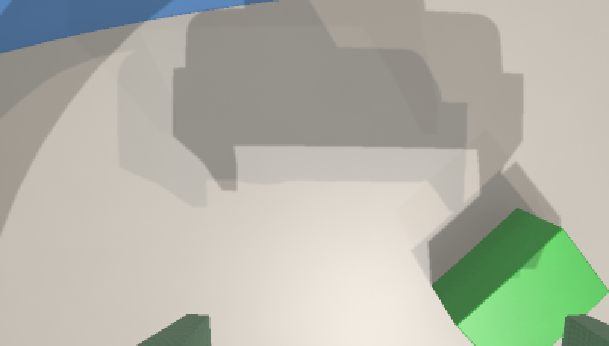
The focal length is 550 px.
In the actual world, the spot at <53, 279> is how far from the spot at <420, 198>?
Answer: The distance is about 171 millimetres.
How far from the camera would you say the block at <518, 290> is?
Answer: Maybe 175 millimetres.
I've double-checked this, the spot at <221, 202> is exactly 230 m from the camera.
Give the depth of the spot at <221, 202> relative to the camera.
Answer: That 230 m doesn't fit this picture. I'd estimate 229 millimetres.
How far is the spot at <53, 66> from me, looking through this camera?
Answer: Looks like 228 millimetres.
